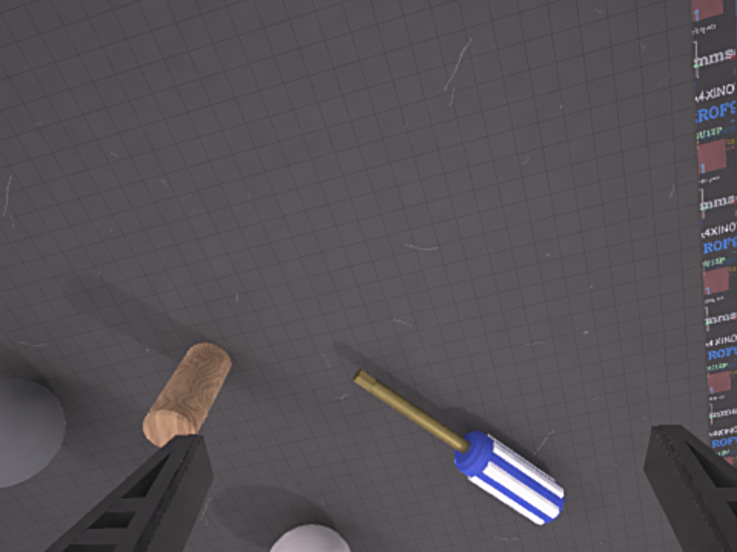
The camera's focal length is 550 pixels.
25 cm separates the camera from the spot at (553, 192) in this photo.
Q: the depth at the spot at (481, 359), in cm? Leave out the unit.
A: 30
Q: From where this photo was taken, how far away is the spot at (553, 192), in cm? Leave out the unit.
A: 25
